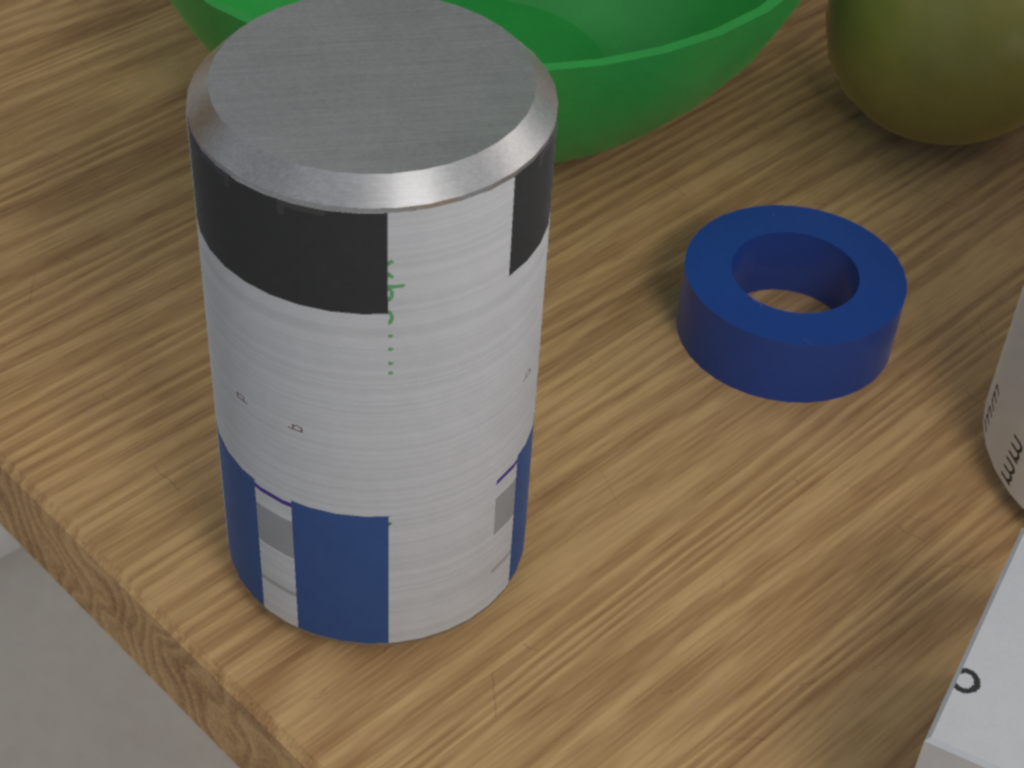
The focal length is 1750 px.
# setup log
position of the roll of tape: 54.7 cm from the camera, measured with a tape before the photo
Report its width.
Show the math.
Depth: about 54.7 cm, as given
Edge pixels: (681, 287), (898, 320)
Apparent size = sqrt((898 - 681)^2 + (320 - 287)^2) = 219 px
True size = depth * apparent size / focal length = 54.7 * 219 / 1750 = 6.8 cm
